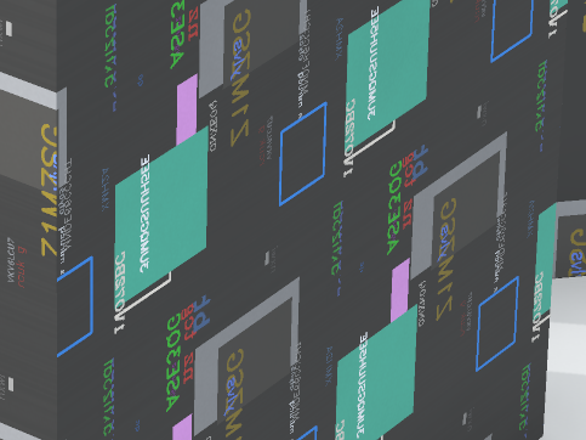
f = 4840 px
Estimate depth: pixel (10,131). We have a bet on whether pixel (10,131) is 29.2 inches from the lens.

34.3 inches

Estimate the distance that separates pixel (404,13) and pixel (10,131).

4.5 inches

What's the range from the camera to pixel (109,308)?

35.3 inches

